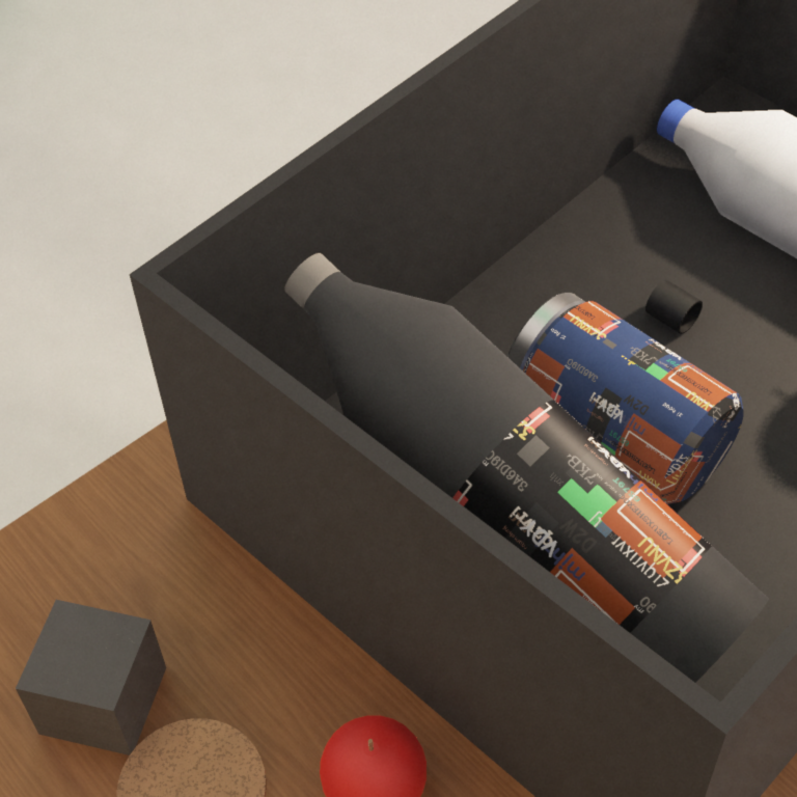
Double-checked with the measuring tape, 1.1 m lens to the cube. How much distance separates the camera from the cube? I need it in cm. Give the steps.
Depth = 110.0 cm (your figure)
Answer: 110.0 cm
